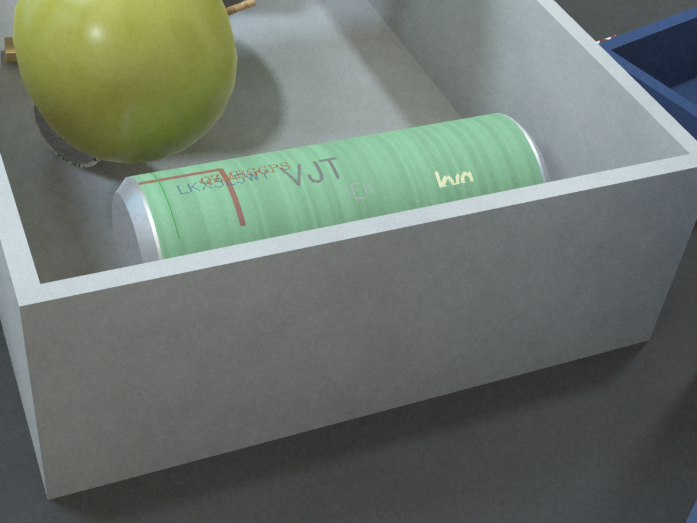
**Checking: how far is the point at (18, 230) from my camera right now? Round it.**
About 28 cm.

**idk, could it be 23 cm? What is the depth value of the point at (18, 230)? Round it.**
About 28 cm.

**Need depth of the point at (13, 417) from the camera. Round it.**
About 33 cm.

